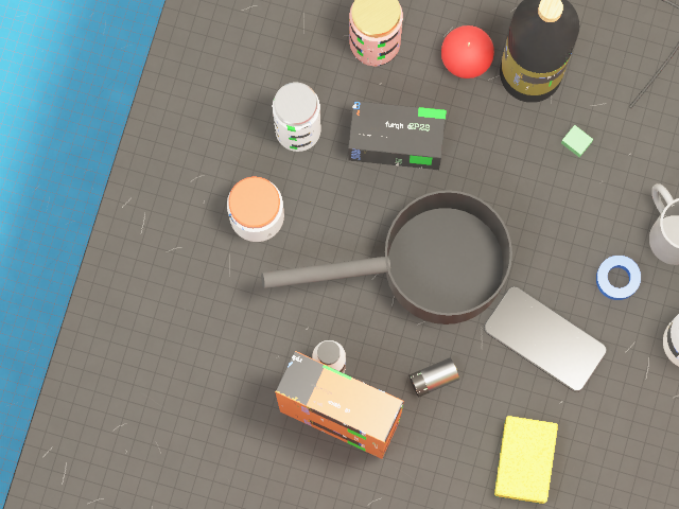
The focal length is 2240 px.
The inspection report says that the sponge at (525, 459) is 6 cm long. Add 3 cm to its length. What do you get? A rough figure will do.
9 cm
